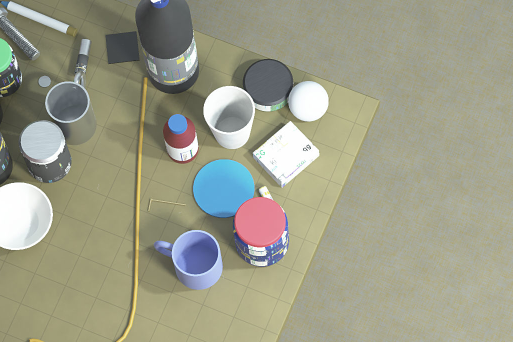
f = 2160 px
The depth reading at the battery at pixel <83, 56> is 3.65 metres.
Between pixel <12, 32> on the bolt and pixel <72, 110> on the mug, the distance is 0.17 metres.
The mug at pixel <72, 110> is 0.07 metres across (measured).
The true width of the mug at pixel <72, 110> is 0.07 metres.
